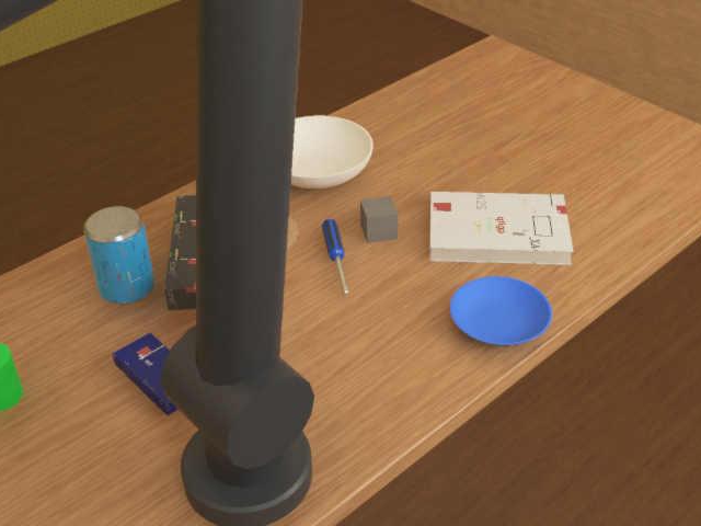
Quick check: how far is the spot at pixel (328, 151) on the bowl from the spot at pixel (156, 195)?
65.3 inches
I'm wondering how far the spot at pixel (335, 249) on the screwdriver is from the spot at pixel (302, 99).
90.3 inches
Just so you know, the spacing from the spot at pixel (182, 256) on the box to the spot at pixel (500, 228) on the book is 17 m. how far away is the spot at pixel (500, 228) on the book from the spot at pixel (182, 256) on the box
That 17 m doesn't fit this picture. I'd estimate 17.2 inches.
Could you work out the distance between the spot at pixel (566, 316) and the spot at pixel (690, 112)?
93.4 inches
